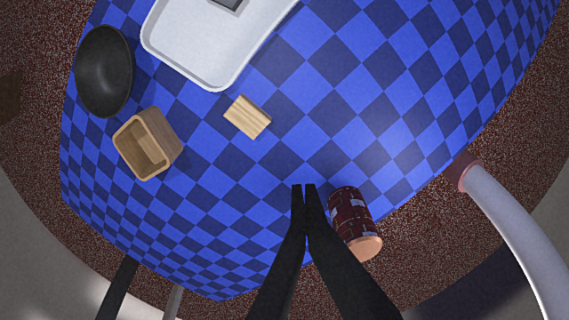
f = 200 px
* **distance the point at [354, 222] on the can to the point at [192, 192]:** 28.7 cm
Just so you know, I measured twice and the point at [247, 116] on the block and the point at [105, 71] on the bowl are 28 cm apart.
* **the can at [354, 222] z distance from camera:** 27.5 cm
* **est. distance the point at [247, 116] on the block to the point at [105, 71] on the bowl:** 28 cm
